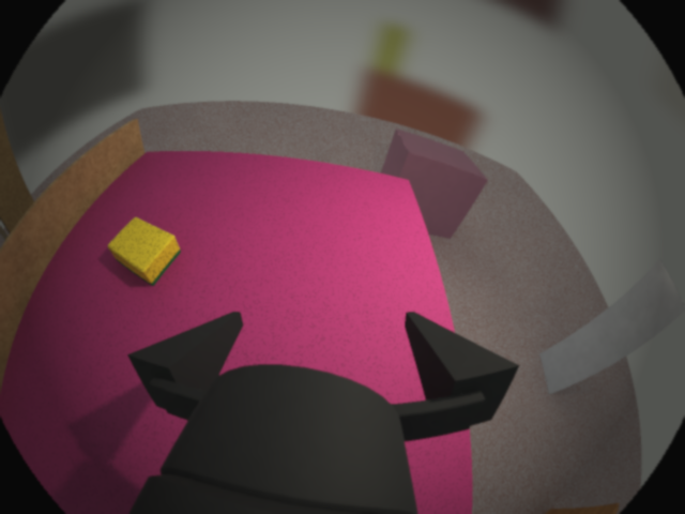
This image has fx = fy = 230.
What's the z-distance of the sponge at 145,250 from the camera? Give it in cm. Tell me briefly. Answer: About 23.2cm.
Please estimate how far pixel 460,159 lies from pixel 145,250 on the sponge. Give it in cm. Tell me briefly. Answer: ~185.2cm
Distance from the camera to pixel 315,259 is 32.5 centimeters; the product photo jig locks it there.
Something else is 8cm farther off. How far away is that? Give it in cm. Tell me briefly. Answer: It works out to 40.5cm.
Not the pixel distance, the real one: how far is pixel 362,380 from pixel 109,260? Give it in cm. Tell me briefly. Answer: It comes to 40.5cm.
